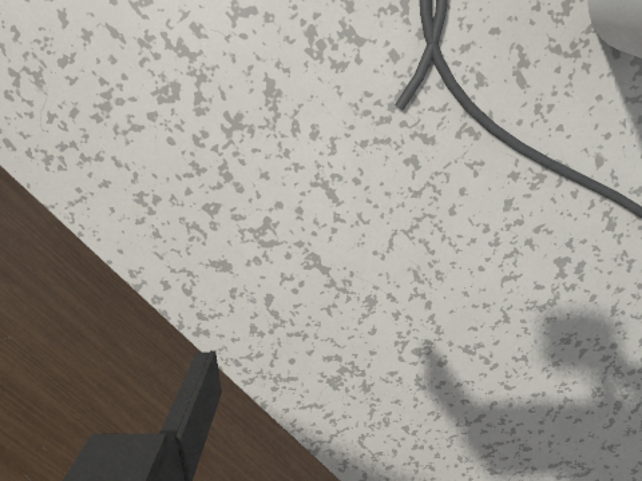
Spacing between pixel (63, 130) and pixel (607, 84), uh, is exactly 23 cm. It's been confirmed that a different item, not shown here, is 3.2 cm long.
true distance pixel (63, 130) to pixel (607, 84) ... 23 cm
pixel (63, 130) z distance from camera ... 20.7 cm
